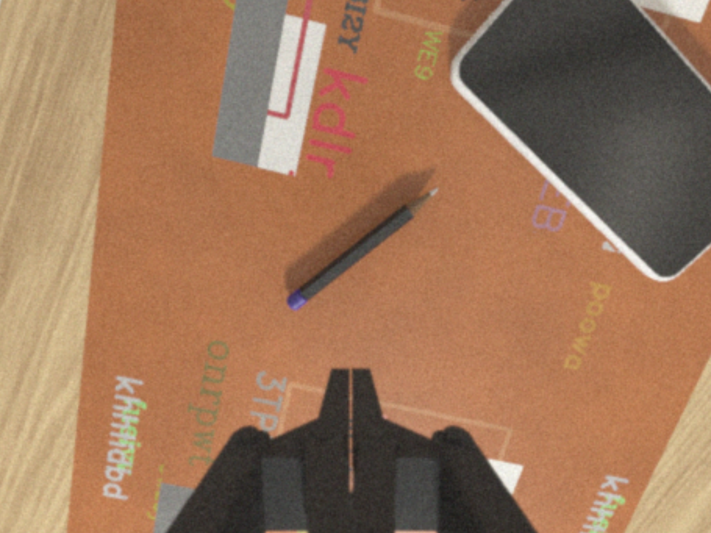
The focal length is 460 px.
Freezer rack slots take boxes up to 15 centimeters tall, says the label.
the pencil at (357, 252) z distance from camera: 21 centimeters.
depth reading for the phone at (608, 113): 19 centimeters.
